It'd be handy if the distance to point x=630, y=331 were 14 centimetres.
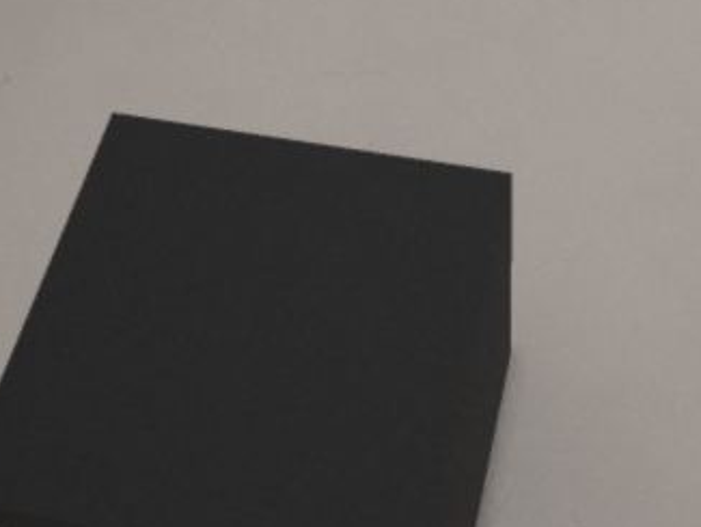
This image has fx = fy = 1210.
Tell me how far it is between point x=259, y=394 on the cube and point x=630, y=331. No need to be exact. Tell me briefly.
Straight-line distance, point x=259, y=394 on the cube to point x=630, y=331: 7 centimetres.

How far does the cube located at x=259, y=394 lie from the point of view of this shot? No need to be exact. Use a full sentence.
Along the camera's viewing axis, the cube located at x=259, y=394 is 11 centimetres out.

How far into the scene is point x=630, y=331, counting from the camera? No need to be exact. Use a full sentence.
The distance between the lens and point x=630, y=331 is 16 centimetres.

